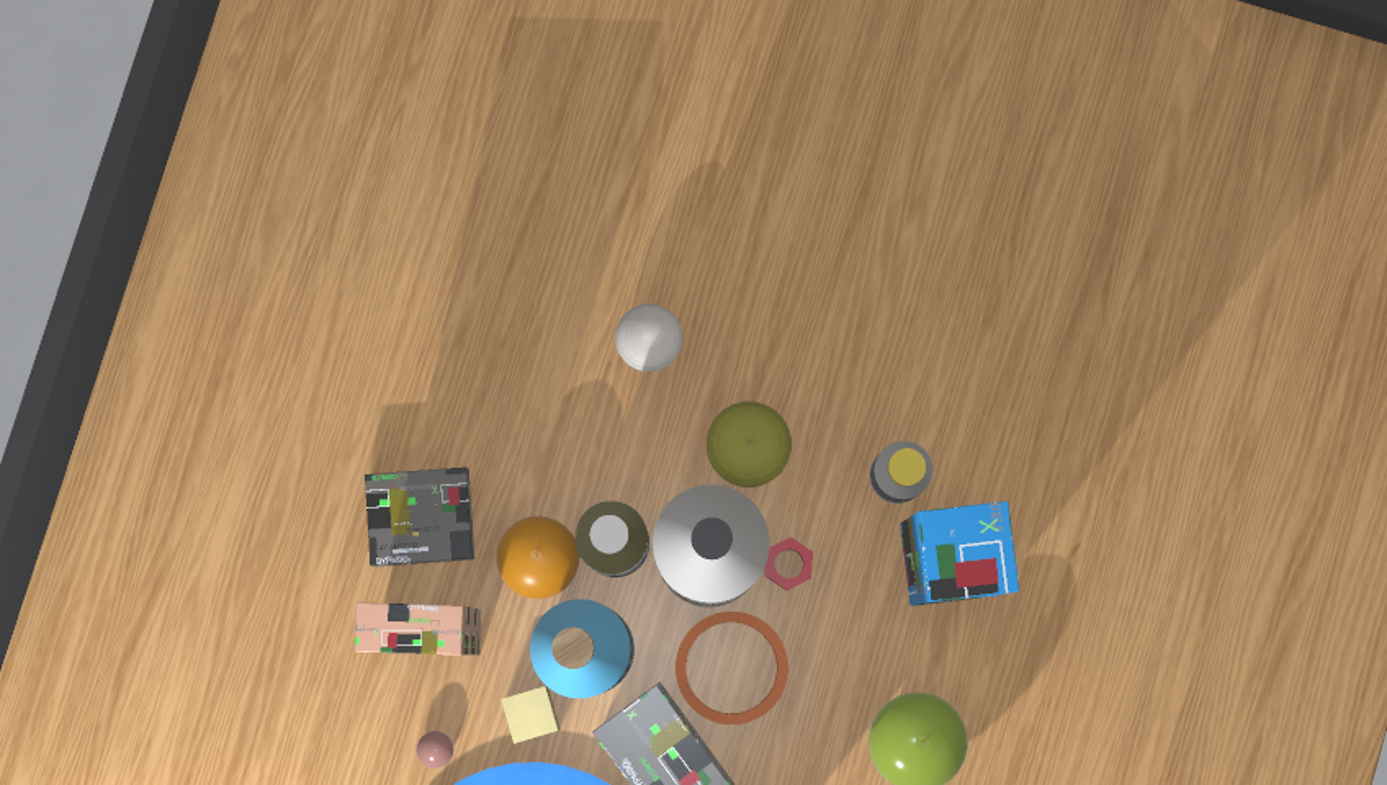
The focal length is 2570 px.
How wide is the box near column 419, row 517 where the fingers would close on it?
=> Around 8 cm, I'd say.
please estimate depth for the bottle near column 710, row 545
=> I'd say 185 cm.
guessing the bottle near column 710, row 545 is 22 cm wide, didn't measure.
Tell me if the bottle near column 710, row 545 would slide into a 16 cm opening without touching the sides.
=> yes
